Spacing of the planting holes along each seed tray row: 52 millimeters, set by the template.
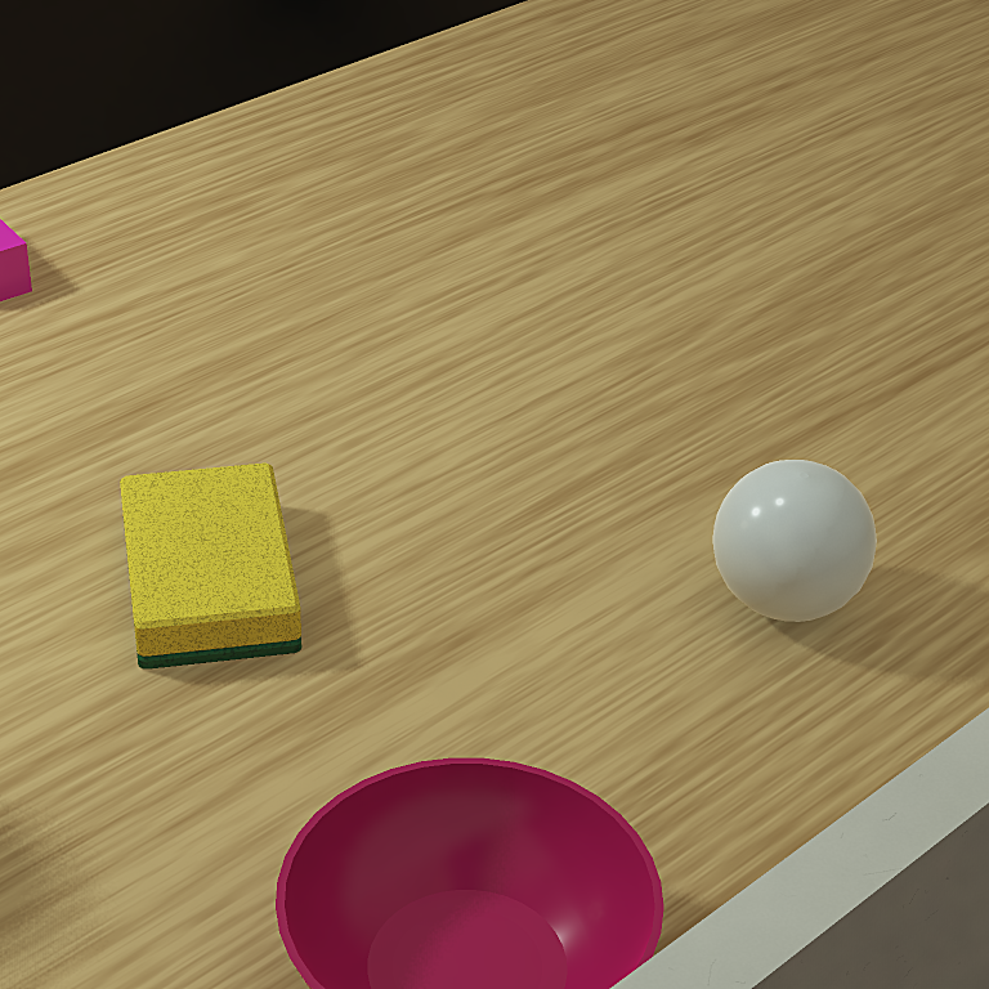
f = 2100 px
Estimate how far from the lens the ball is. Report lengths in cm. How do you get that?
Actual span ≈ 6.5 cm
Edge pixels: (737, 483), (851, 597)
Span in pixels = √((851 - 737)² + (597 - 483)²) = 161 px
Depth = focal length × actual span / span in pixels = 2100 × 6.5 / 161 = 84.8 cm
